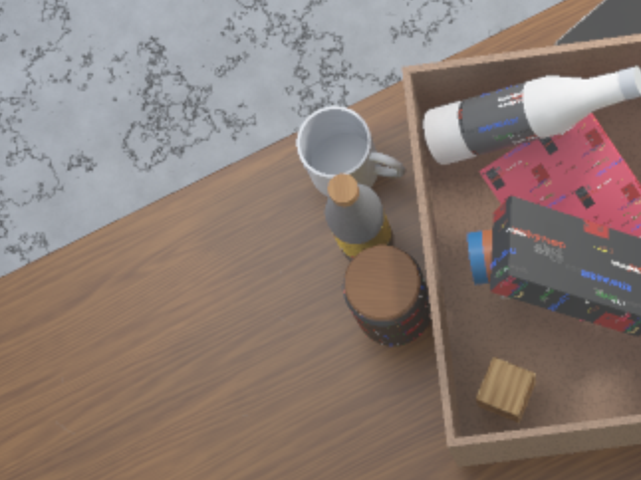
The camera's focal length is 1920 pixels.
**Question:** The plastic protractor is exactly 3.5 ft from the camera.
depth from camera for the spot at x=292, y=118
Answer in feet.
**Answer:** 9.5

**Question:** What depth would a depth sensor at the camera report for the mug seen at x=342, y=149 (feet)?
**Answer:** 7.1

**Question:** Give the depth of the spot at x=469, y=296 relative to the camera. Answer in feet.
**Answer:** 6.9

